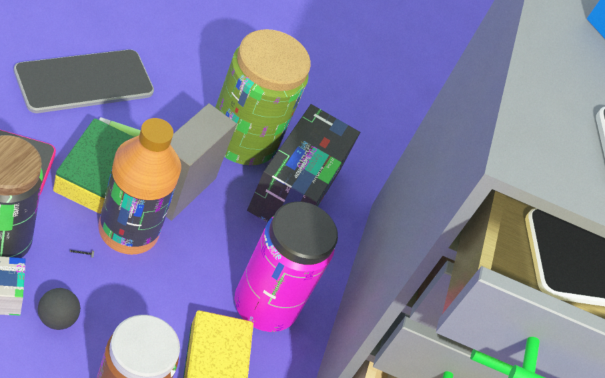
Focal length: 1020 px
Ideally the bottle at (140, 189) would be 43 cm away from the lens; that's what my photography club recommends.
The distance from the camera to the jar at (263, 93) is 106 cm.
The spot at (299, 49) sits 109 cm from the camera.
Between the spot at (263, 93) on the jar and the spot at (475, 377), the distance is 40 cm.
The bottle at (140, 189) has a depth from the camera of 96 cm.
